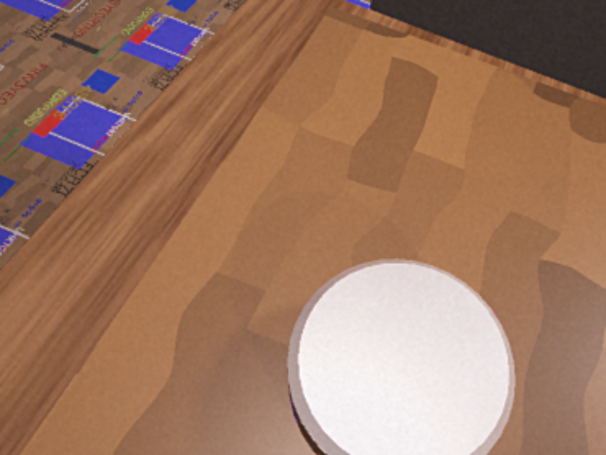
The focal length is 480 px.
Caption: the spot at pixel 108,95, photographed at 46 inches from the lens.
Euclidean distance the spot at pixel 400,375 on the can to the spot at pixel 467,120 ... 7 inches.
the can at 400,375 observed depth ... 6 inches.
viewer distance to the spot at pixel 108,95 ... 46 inches.
